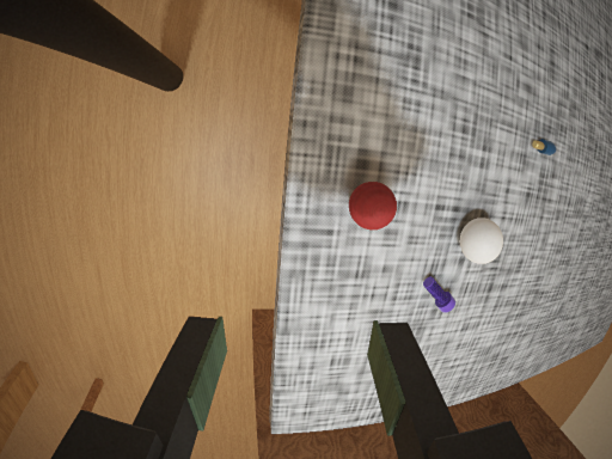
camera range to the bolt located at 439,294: 26 centimeters.
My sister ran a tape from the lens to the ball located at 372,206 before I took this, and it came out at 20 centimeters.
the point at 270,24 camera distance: 80 centimeters.
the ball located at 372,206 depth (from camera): 20 centimeters.
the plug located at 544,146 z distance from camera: 24 centimeters.
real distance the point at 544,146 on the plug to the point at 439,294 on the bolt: 19 centimeters.
